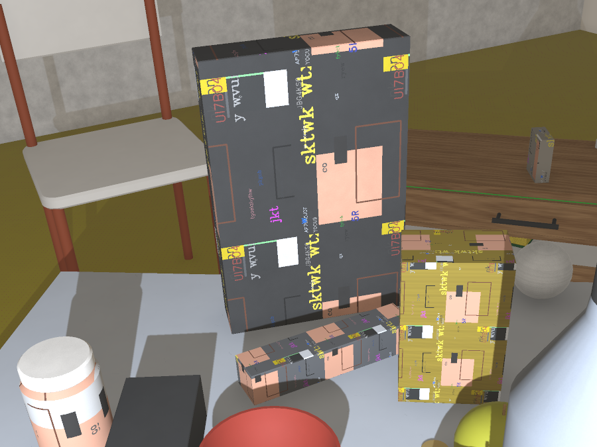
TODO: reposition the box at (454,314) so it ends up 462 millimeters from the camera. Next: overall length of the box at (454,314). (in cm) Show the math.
Depth ~ 69.1 cm
Edge pixels: (454, 403), (459, 230)
Apparent size = sqrt((459 - 454)**2 + (403 - 230)**2) = 173 px
Focal length ~ 740 px
True size = depth * apparent size / focal length = 69.1 * 173 / 740 = 16.2 cm
